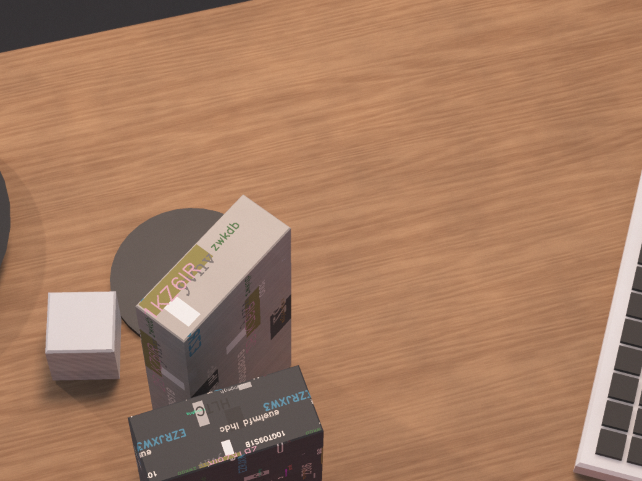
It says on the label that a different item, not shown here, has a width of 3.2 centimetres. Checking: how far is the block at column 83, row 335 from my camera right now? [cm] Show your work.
Physical size ≈ 4.3 cm
Edge pixels: (46, 336), (120, 336)
Apparent size = 120 - 46 = 74 px
Focal length ≈ 1810 px
Depth = focal length · physical size / apparent size = 1810 · 4.3 / 74 = 105.2 cm
